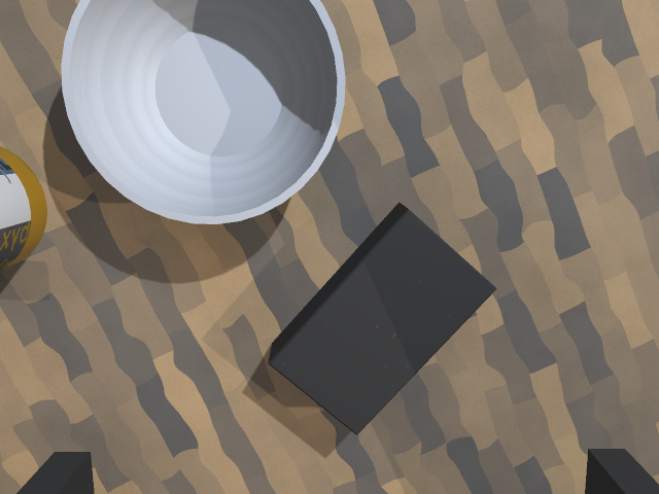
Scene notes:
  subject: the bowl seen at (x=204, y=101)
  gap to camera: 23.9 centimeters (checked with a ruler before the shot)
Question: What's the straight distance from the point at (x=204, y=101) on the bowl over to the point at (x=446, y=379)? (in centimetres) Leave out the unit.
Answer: 16.5

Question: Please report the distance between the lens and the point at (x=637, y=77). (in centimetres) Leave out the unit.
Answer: 24.6

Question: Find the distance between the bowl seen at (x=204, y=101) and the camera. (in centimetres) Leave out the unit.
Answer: 23.9

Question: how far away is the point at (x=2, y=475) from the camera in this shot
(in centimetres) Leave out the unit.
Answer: 27.2

